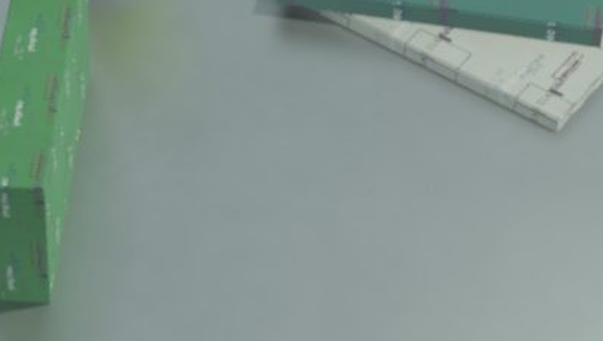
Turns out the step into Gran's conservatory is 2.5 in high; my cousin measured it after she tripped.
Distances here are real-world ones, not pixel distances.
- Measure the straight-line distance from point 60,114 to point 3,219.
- Approx. 2.6 in.
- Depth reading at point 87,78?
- Approx. 52.2 in.
